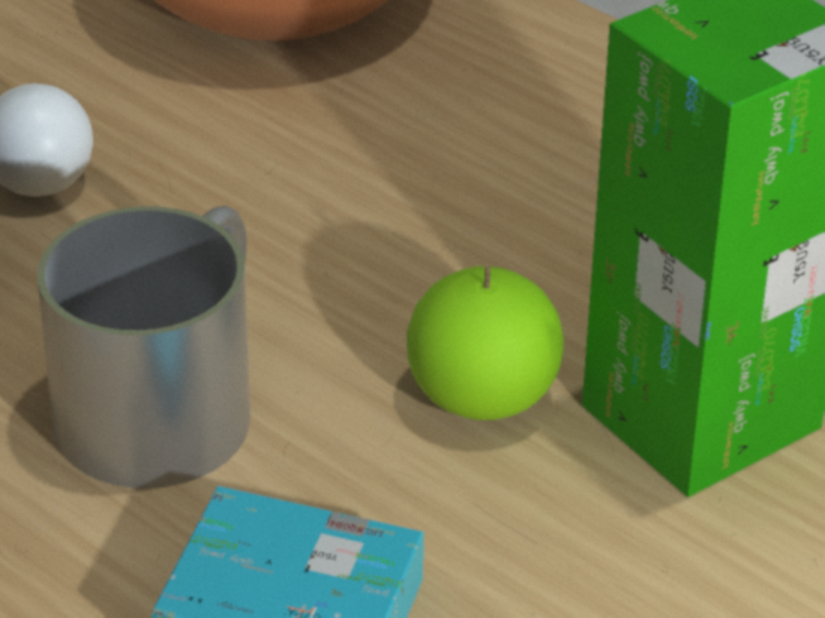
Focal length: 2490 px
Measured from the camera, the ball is 1.137 m away.
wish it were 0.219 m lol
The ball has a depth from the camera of 1.137 m.
